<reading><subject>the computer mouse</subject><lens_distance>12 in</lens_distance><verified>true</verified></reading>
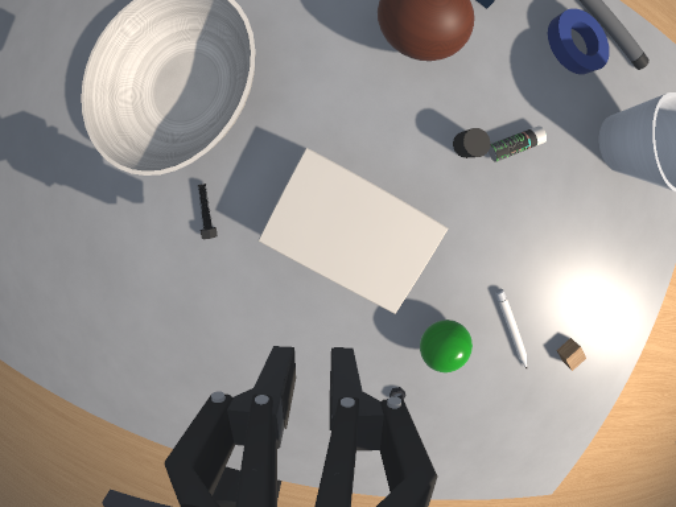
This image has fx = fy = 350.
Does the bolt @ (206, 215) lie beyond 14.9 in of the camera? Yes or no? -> no
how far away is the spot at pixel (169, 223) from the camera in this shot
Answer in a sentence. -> Relative to the camera, the spot at pixel (169, 223) sits at a depth of 10.4 in.
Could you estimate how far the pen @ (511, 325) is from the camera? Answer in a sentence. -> The range from the camera to the pen @ (511, 325) is 10.6 in.
